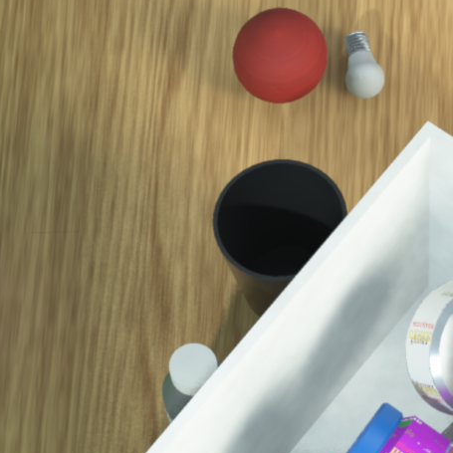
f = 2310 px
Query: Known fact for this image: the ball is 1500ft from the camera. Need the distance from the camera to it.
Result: About 5.2ft, going by the photo. Is 1500ft a typo?
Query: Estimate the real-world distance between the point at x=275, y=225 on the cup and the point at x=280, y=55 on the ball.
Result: 0.4ft
